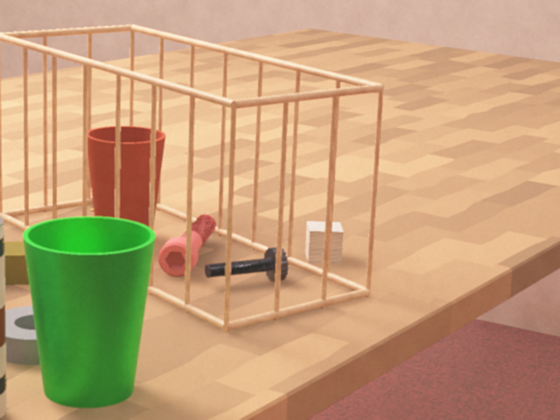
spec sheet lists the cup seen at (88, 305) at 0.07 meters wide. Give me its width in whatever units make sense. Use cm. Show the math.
Physical size = 7.0 cm (given)
Answer: 7.0 cm
